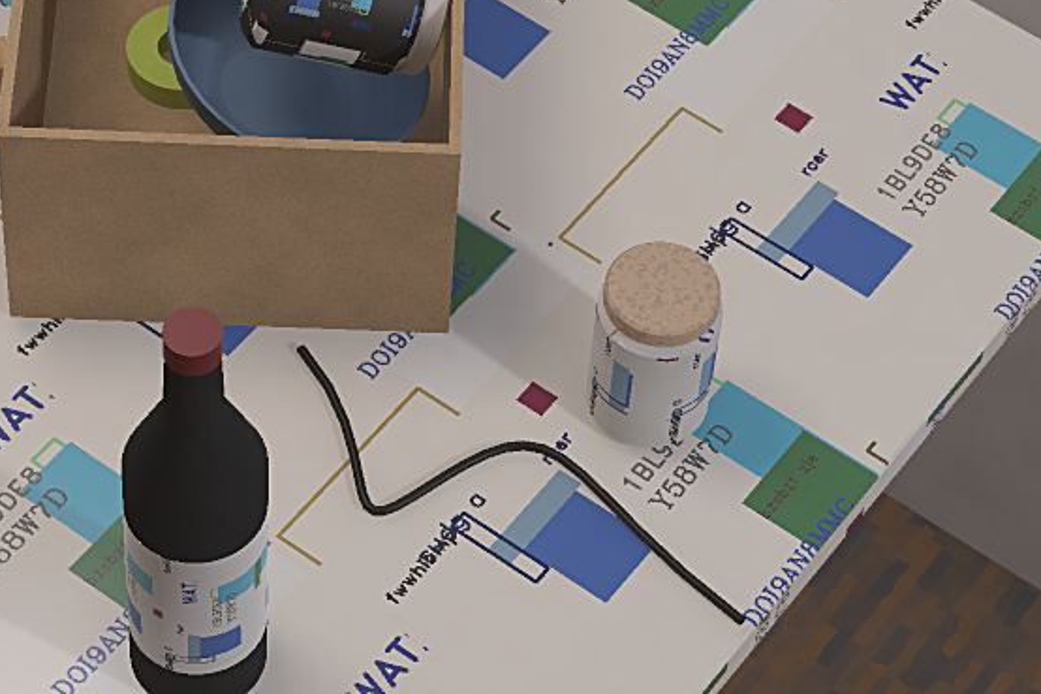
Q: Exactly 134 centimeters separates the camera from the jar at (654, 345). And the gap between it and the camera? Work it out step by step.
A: Depth: about 134.0 cm, as given
There's nothing to calculate: the depth is 134.0 cm.
